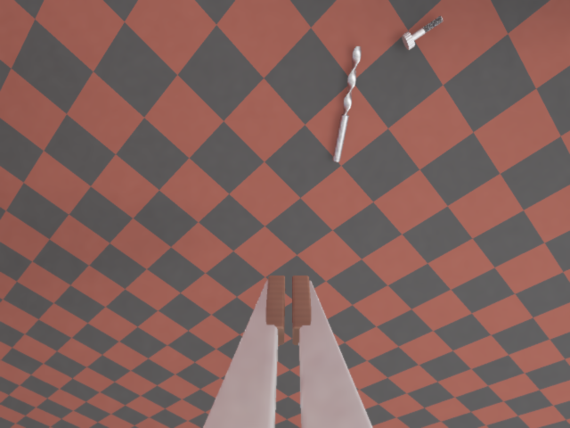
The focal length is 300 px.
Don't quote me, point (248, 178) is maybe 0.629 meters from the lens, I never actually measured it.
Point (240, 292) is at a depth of 0.234 meters.
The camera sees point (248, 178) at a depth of 0.184 meters.
